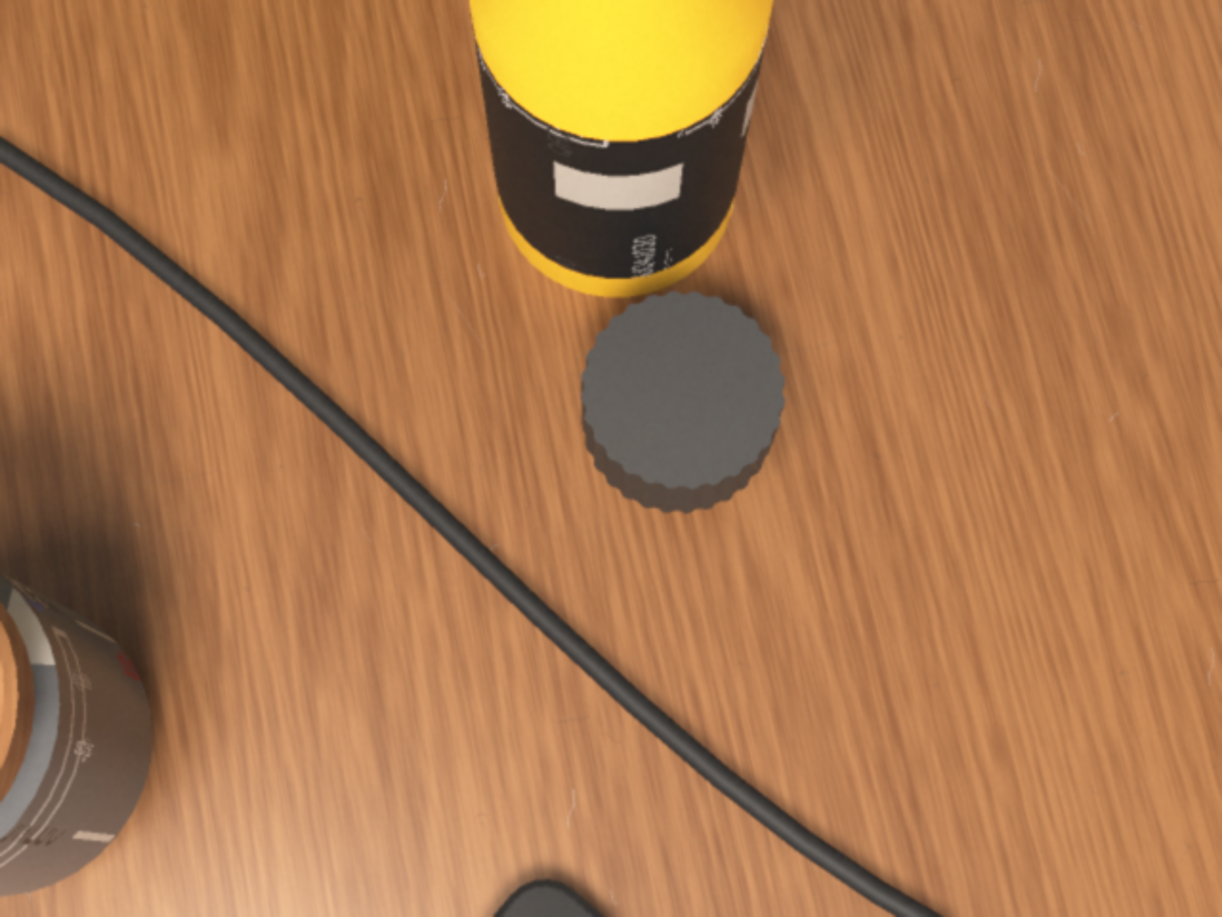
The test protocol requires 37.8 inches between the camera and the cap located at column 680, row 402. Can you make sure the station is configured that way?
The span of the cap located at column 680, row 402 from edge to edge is 1.9 inches.
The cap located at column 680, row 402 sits 17.5 inches from the camera.
